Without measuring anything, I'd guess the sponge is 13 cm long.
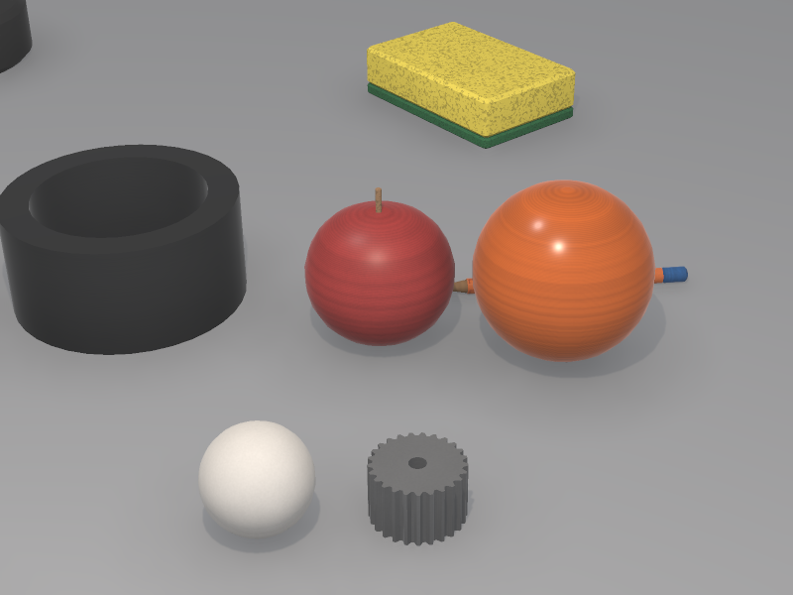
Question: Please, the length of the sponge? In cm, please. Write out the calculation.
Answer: Depth ≈ 77.3 cm
Opposite edges: (371, 45), (560, 121)
Size in pixels = √((560 - 371)² + (121 - 45)²) = 204 px
Focal length ≈ 1370 px
Physical size = depth × size in pixels / focal length = 77.3 × 204 / 1370 = 11.5 cm
